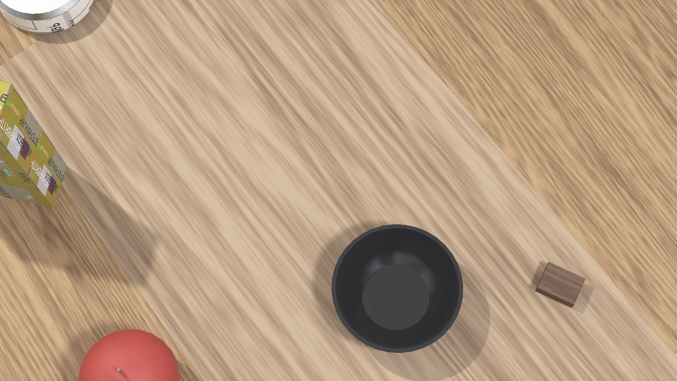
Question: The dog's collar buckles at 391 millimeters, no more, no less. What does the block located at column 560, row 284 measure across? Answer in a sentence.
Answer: The width of the block located at column 560, row 284 is 30 millimeters.

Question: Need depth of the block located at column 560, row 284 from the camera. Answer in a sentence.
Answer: The block located at column 560, row 284 is at a depth of 917 millimeters.

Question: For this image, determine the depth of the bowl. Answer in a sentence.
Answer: The scene depth at the bowl is 925 millimeters.

